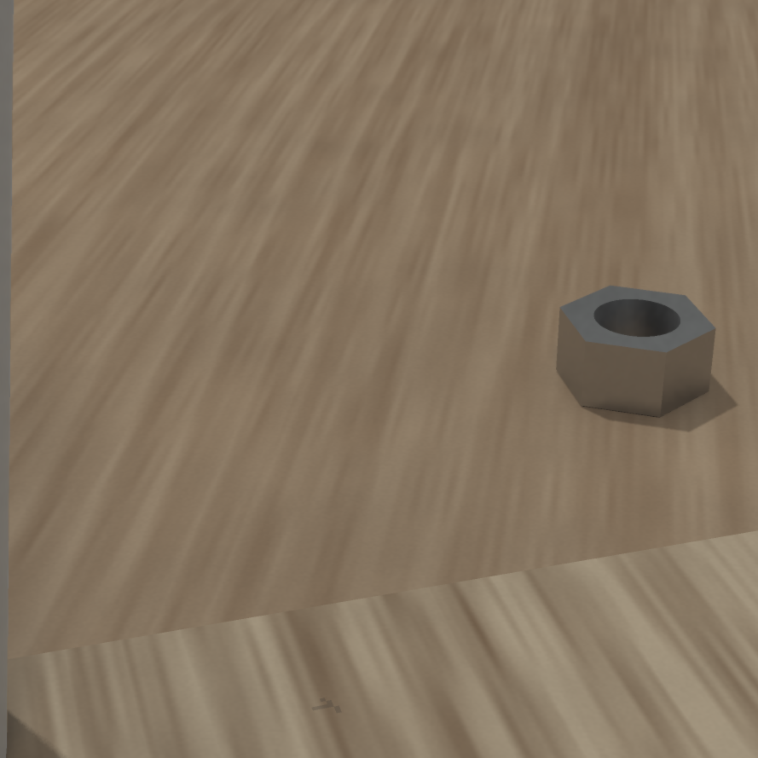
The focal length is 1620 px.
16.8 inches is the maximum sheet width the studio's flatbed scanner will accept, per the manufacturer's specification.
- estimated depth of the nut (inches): 11.6
